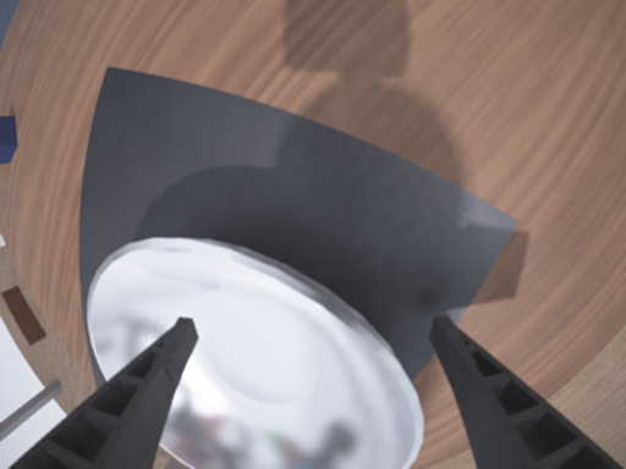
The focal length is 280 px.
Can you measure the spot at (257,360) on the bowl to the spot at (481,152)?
roughly 151 mm
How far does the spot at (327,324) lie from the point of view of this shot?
roughly 120 mm
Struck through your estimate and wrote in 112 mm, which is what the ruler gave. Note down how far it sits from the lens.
112 mm
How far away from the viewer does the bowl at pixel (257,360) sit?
roughly 134 mm
